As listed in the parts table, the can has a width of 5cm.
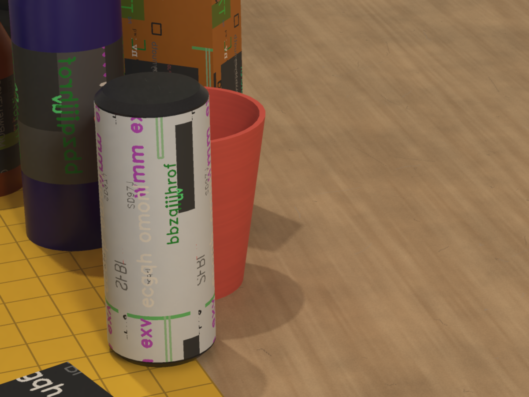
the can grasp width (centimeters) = 5
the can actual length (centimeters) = 13
